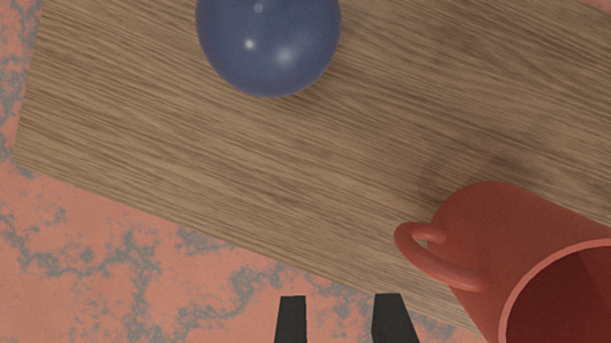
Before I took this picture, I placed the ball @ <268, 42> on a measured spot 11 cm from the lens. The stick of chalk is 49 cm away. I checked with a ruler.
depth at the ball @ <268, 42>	11 cm.
